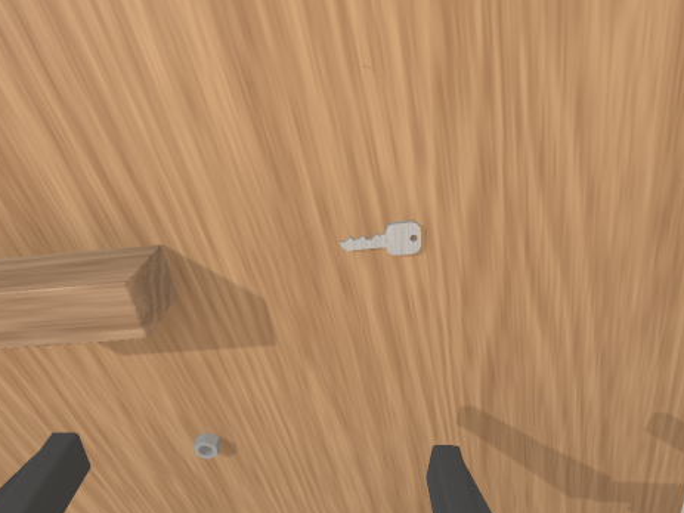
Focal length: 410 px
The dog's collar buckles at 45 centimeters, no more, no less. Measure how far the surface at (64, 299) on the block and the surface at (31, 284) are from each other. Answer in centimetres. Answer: around 2 centimeters
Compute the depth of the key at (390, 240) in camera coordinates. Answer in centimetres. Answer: around 21.7 centimeters
